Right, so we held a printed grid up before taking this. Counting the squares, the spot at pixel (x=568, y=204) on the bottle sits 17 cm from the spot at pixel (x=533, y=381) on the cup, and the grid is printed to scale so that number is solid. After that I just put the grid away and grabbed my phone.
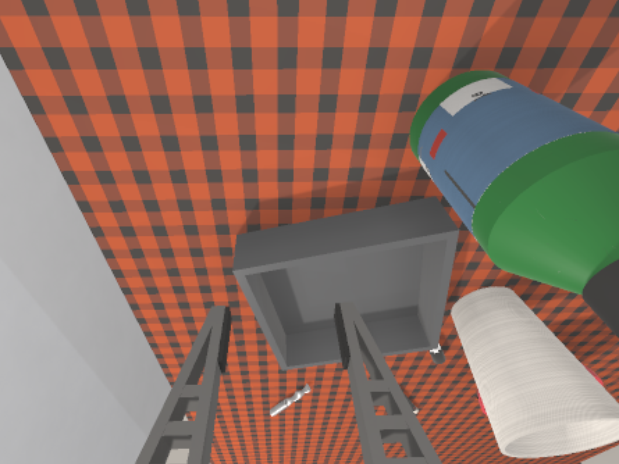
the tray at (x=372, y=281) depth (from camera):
25 cm
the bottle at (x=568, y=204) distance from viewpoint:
10 cm
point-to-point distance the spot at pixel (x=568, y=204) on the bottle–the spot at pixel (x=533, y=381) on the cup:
17 cm
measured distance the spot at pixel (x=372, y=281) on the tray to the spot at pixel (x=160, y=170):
17 cm
